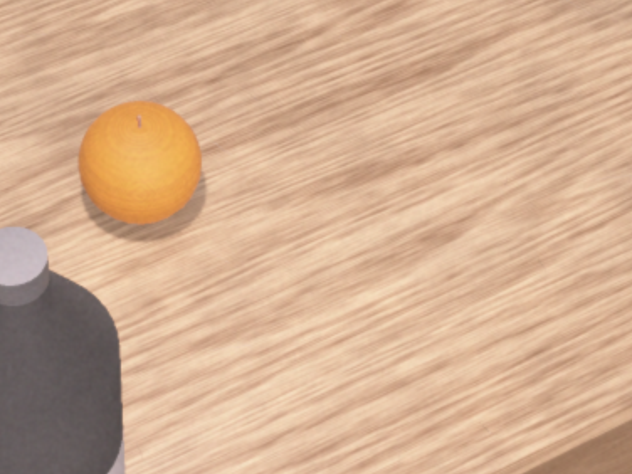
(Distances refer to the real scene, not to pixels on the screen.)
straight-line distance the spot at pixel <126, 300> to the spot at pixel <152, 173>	0.08 m.
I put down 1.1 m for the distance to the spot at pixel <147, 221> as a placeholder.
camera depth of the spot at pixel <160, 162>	1.01 m.
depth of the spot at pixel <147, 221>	1.04 m.
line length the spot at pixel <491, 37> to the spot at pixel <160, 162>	0.3 m.
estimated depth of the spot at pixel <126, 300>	1.03 m.
